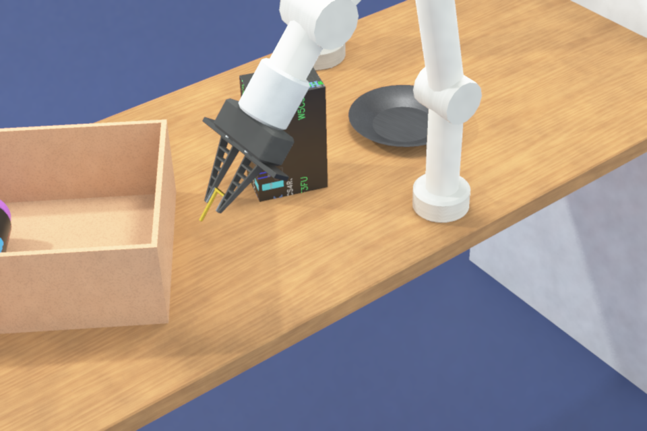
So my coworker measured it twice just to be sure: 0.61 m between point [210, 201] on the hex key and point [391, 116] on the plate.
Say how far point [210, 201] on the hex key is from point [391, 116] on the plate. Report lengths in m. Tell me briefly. Based on your figure, 0.61 m.
